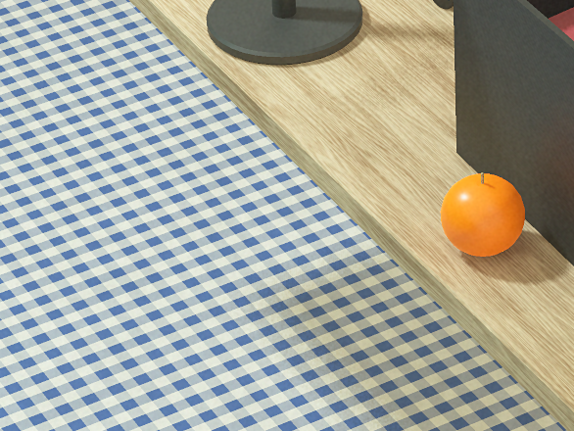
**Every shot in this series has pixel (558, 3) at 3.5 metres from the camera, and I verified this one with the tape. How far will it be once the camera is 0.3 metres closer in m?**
3.2 metres

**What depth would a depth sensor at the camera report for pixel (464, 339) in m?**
~5 metres

